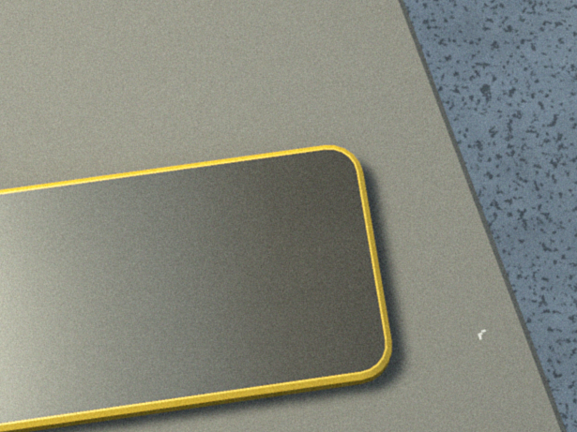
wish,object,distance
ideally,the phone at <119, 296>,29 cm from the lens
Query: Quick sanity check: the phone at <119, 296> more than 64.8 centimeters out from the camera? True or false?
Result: false
